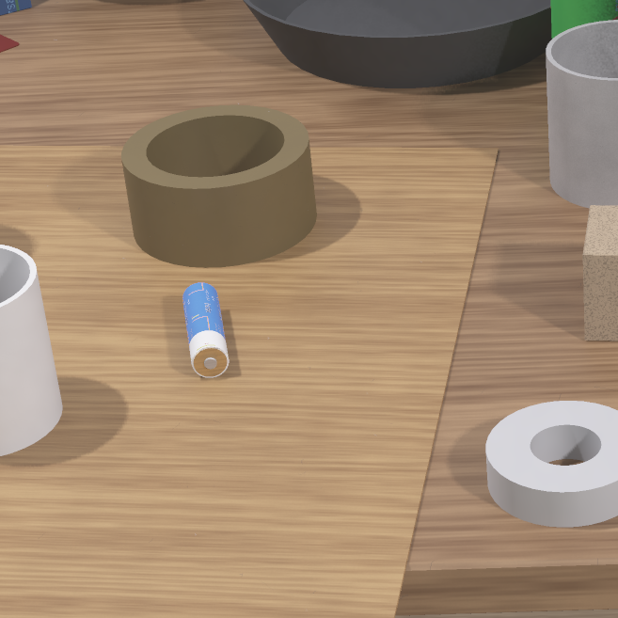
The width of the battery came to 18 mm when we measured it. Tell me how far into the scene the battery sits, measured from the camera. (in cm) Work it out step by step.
True span ≈ 1.8 cm (as stated)
Opposite edges: (187, 333), (223, 327)
Span in pixels = √((223 − 187)² + (333 − 327)²) = 36 px
Focal length ≈ 2030 px
Distance = focal length × true span ÷ span in pixels = 2030 × 1.8 ÷ 36 = 101.5 cm
